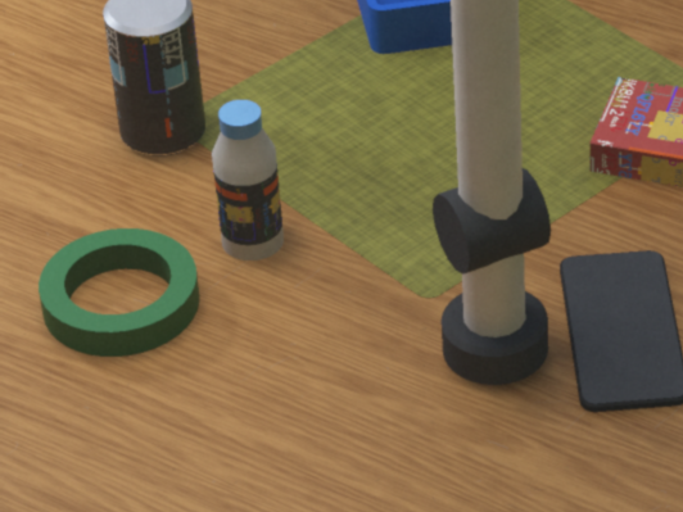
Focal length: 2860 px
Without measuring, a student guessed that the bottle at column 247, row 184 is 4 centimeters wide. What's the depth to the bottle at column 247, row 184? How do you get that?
Real size ≈ 4.4 cm
Opposite edges: (216, 183), (277, 177)
Size in pixels = sqrt((277 - 216)^2 + (183 - 177)^2) = 61 px
Depth = focal length * real size / size in pixels = 2860 * 4.4 / 61 = 206.3 cm
